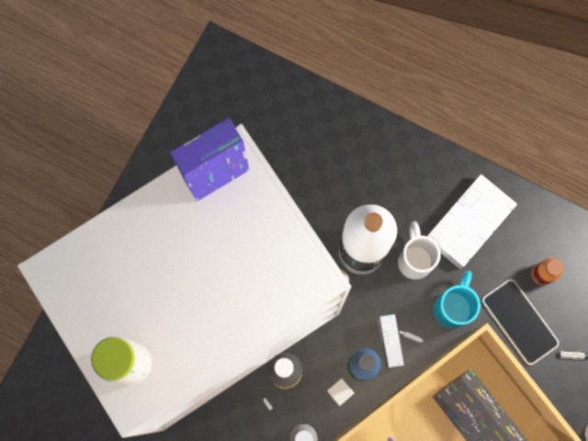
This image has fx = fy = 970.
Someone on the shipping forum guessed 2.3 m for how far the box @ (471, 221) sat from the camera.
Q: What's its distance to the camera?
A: Somewhere near 1.84 m.
